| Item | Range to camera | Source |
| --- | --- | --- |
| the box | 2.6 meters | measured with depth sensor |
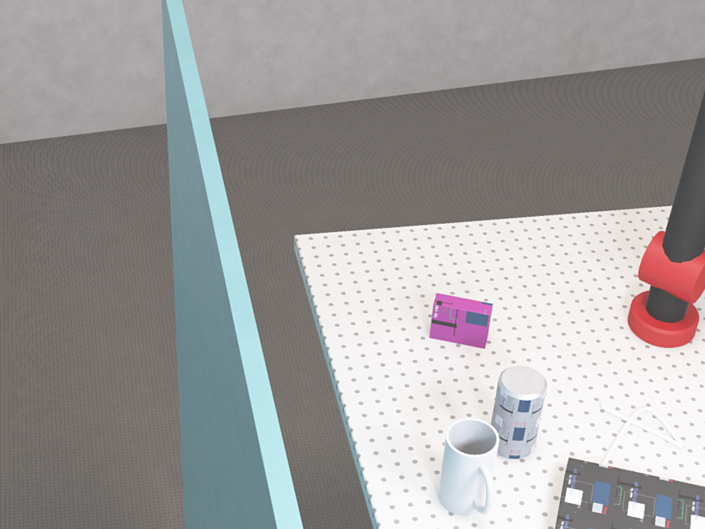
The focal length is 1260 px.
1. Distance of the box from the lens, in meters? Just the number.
2.6
